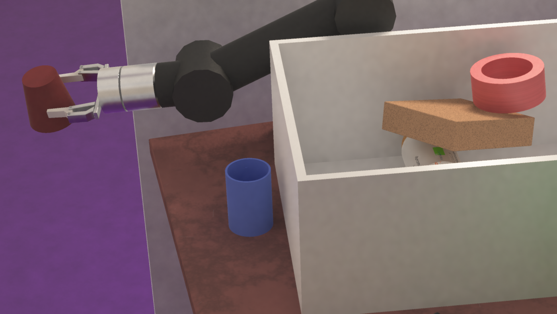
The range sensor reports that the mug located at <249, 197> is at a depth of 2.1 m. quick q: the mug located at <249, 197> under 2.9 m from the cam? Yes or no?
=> yes
